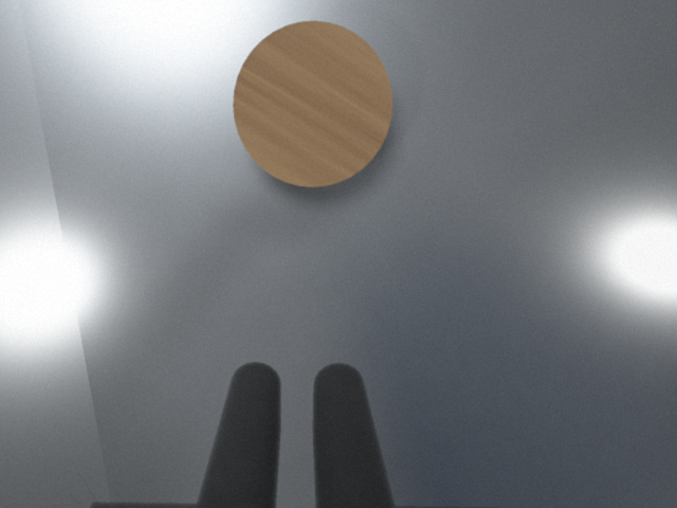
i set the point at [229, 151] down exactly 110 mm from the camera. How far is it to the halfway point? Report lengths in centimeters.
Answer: 5.5 centimeters
